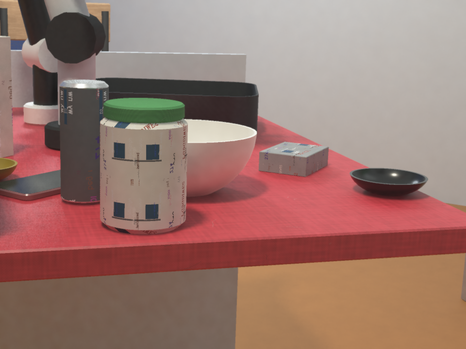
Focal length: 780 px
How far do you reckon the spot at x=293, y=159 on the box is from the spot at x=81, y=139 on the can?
Around 0.318m
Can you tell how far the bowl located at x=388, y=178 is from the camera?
Around 1.002m
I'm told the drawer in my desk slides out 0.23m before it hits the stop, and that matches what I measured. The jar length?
Around 0.137m
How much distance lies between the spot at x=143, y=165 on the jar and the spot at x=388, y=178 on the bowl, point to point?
Around 0.391m
